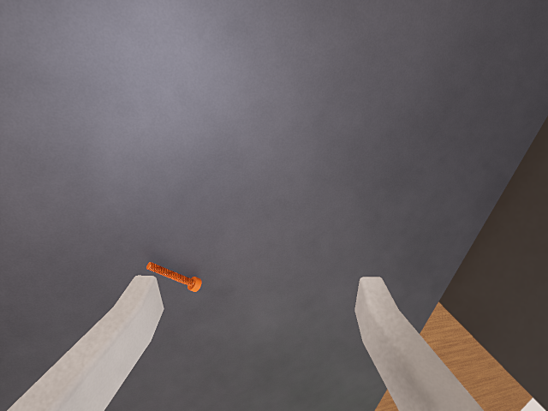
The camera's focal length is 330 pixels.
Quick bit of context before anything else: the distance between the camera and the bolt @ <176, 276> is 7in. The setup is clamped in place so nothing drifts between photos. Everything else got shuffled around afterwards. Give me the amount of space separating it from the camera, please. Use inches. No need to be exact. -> The depth of the bolt @ <176, 276> is 7in.
